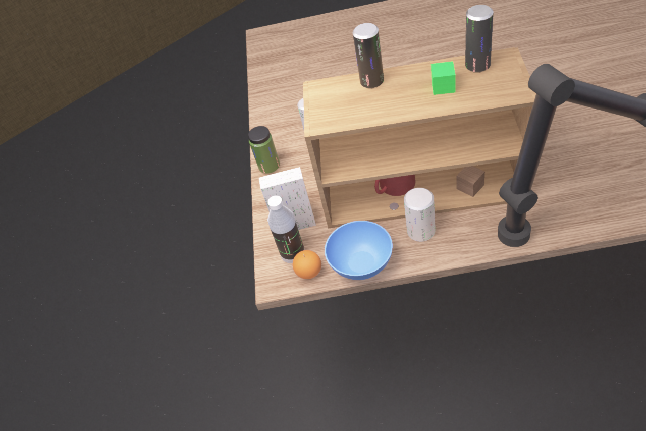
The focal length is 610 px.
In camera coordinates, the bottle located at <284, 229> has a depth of 1.34 metres.
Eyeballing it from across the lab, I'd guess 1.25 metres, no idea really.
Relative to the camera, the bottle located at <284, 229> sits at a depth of 1.34 metres.
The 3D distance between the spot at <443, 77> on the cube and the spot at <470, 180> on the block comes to 0.3 metres.
